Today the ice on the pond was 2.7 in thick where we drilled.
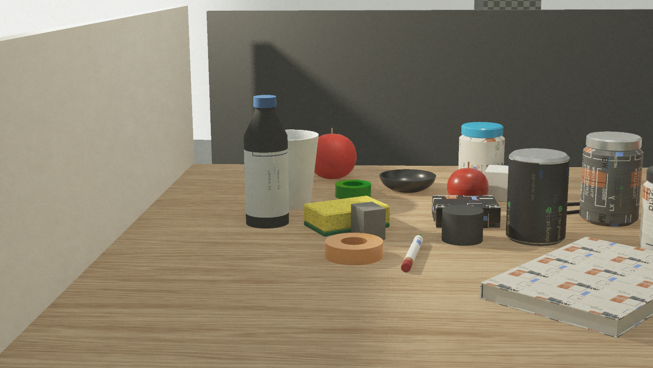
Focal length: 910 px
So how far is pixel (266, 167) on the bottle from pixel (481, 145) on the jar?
14.5 in.
